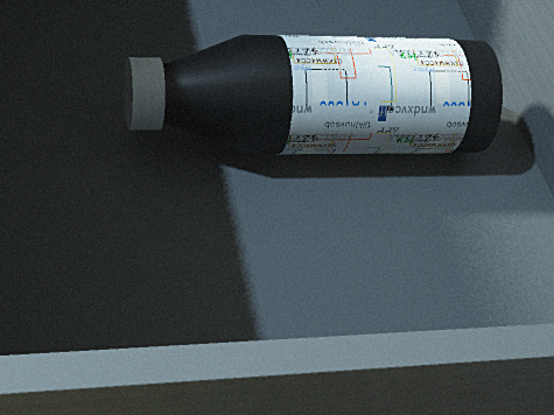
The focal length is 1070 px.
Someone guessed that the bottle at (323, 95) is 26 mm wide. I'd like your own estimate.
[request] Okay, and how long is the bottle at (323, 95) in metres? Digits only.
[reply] 0.16
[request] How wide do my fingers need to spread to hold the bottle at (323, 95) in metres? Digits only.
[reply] 0.049
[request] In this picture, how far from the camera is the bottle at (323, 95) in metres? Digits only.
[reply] 0.439
